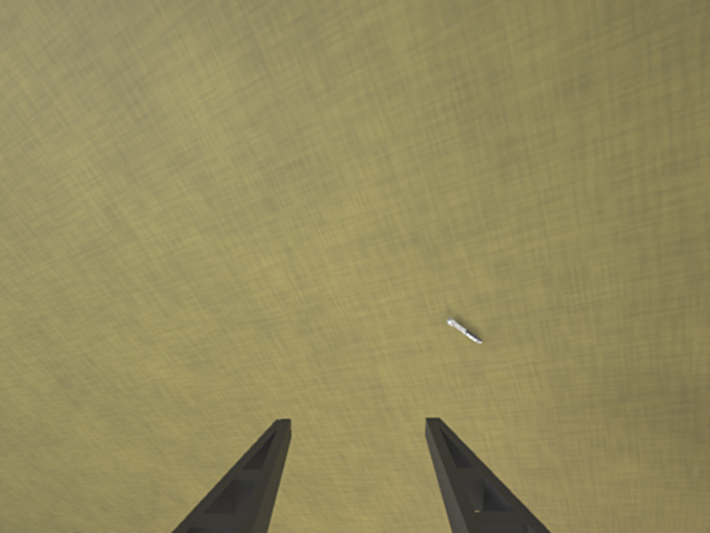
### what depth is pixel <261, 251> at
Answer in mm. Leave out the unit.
189

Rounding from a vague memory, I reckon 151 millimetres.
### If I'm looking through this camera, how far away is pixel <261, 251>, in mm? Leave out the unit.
189

